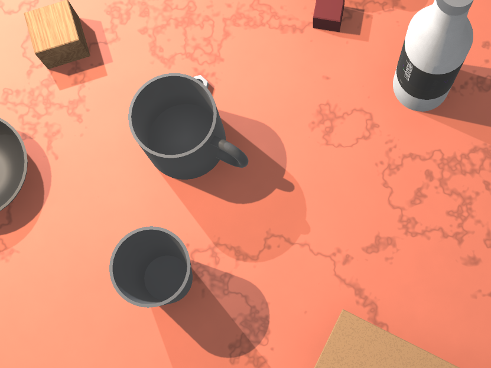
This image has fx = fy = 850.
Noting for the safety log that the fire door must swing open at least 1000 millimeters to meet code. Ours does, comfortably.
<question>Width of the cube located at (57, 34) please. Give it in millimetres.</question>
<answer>About 55 millimeters.</answer>
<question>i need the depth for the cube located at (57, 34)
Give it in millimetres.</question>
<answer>About 882 millimeters.</answer>
